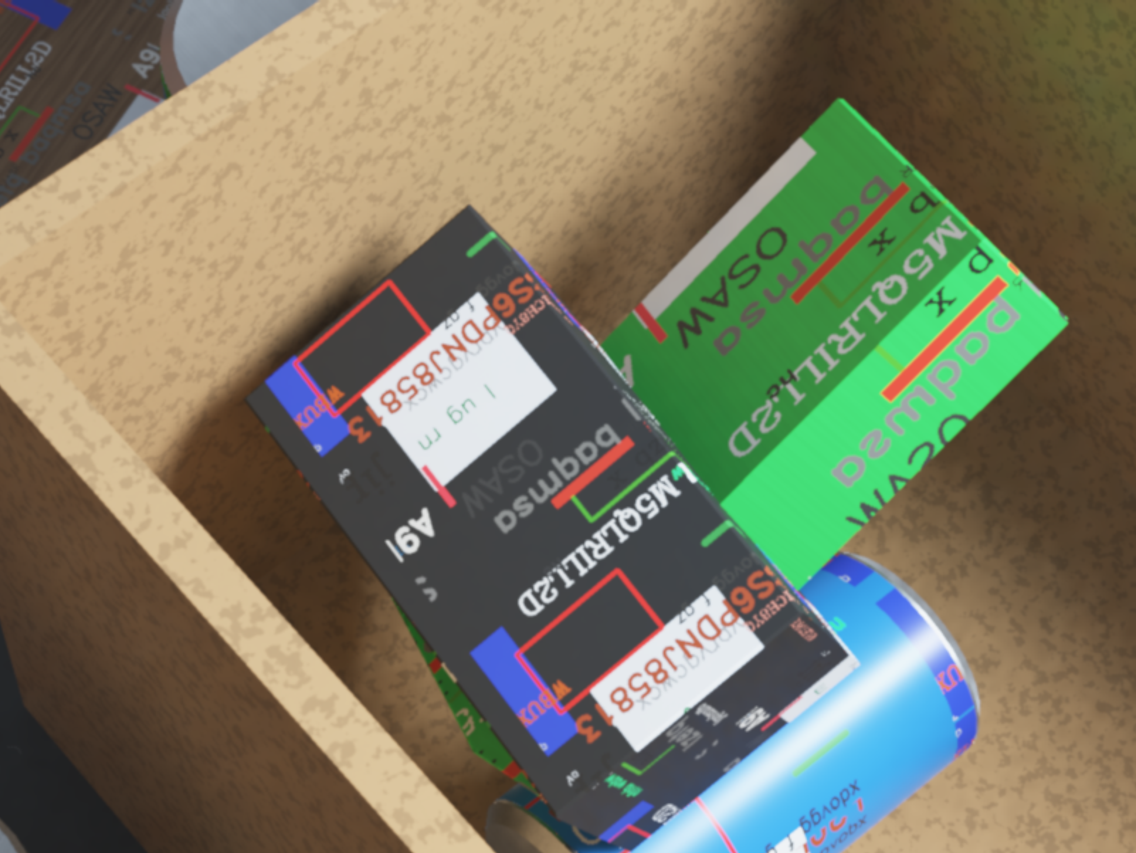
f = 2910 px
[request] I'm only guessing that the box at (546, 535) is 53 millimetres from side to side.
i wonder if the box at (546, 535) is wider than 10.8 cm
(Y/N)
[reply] N
